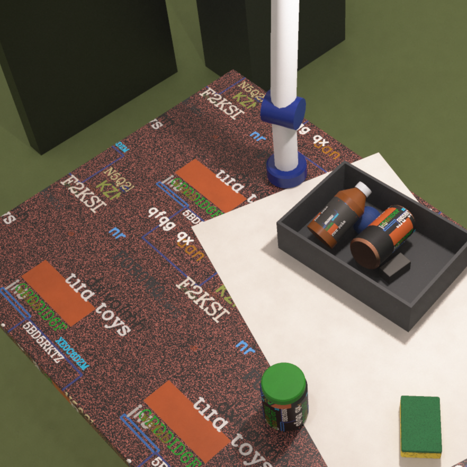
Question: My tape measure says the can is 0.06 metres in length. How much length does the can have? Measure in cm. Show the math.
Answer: Real size = 6.0 cm (as stated)
Answer: 6.0 cm
